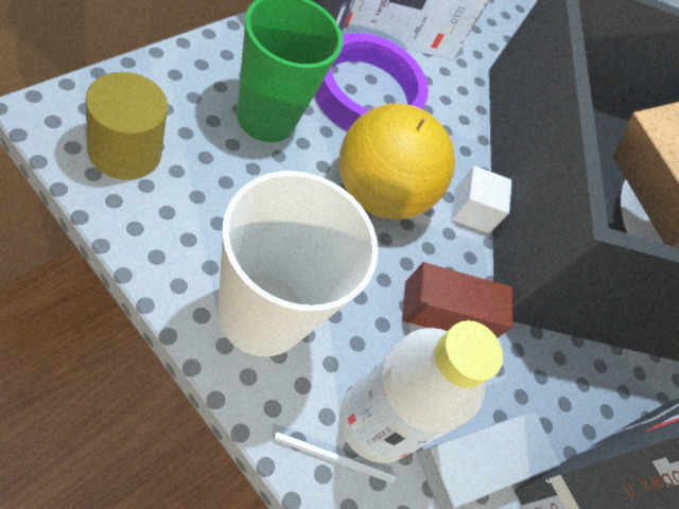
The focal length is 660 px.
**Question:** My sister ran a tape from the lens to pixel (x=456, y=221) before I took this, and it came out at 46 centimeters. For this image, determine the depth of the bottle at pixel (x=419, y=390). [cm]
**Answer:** around 29.1 cm

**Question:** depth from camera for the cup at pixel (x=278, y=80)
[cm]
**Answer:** around 38.4 cm

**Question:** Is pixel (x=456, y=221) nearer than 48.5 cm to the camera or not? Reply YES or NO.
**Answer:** YES

